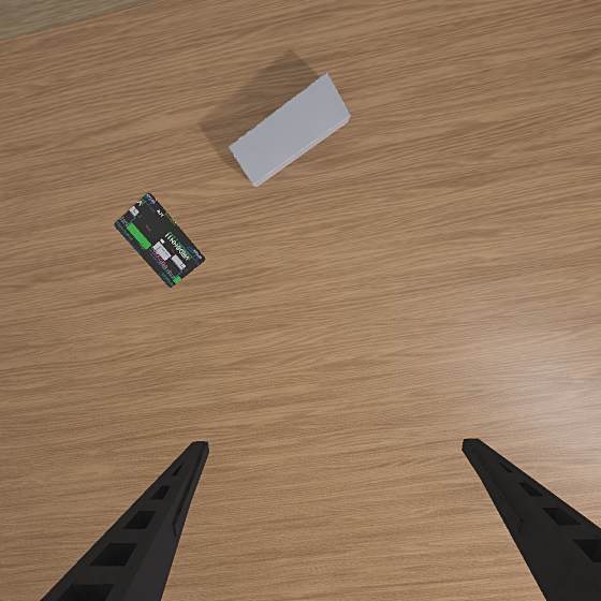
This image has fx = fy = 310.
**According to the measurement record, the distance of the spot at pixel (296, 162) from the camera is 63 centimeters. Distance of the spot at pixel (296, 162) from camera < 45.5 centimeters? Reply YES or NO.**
NO

